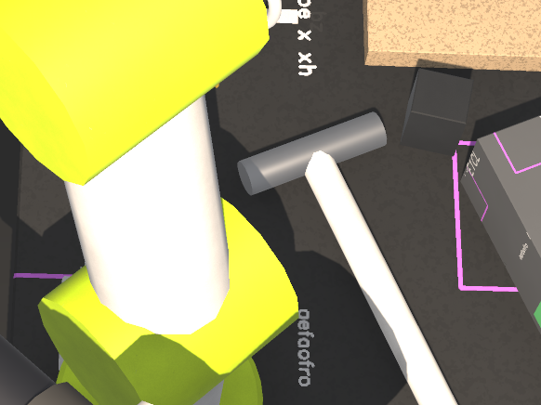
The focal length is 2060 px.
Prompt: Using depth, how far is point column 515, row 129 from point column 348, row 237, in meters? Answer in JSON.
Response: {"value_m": 0.14}

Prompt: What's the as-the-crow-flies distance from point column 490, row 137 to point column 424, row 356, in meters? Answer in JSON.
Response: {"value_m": 0.16}

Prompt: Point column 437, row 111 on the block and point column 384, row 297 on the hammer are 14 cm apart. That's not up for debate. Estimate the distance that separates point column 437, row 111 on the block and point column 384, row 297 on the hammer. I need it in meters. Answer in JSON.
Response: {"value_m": 0.14}

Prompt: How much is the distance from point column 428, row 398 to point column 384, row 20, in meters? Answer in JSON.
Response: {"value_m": 0.3}

